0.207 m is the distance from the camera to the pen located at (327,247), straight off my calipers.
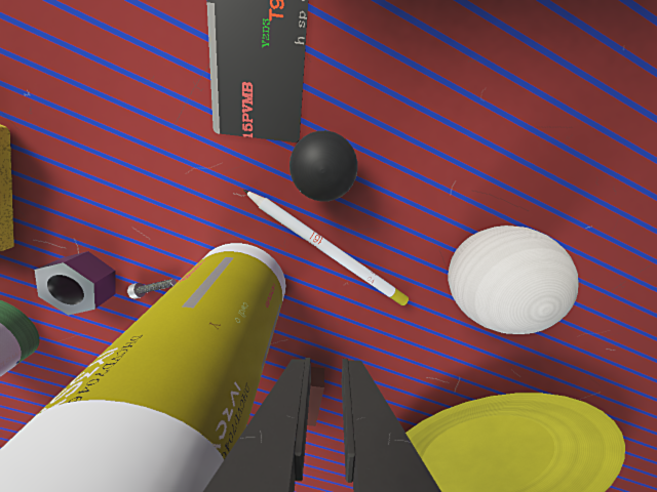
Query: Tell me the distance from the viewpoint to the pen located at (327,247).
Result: That's 0.207 m.
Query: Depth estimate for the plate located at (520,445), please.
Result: It's 0.302 m away.
